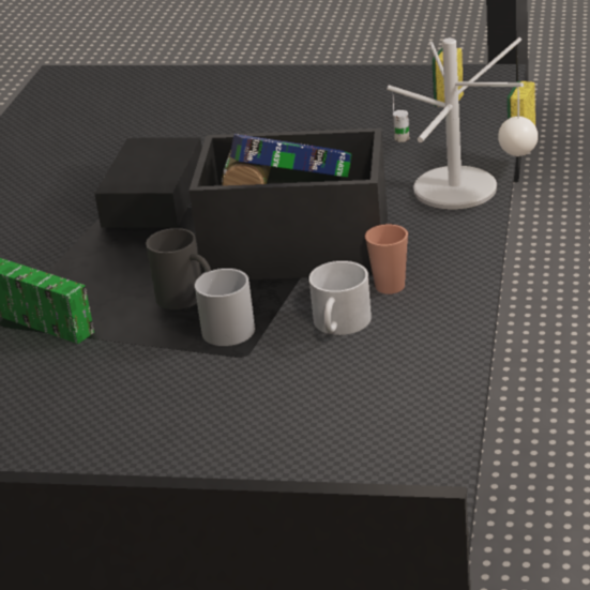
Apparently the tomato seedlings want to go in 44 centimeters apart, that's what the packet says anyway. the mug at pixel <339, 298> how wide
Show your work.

Distance: about 221.7 cm
Opposite edges: (312, 300), (368, 295)
Apparent size = sqrt((368 - 312)^2 + (300 - 295)^2) = 56 px
Focal length: about 1450 px
Physical size = distance * apparent size / focal length = 221.7 * 56 / 1450 = 8.6 cm
